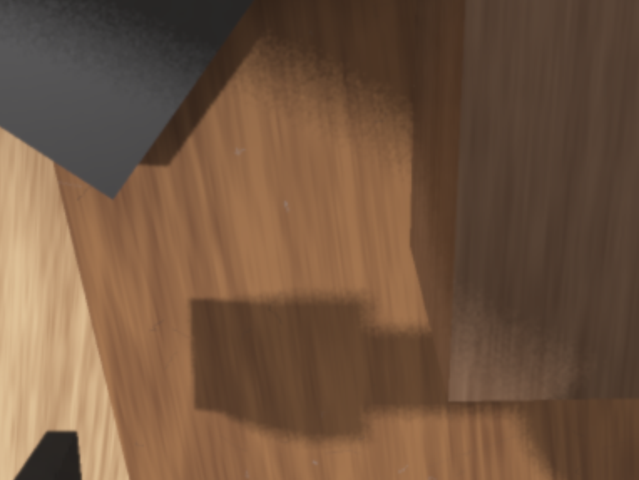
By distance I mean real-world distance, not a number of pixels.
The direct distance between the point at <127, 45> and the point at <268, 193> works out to 40 mm.
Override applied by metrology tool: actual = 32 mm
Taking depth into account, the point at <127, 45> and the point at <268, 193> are 32 mm apart.
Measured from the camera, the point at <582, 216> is 84 mm away.
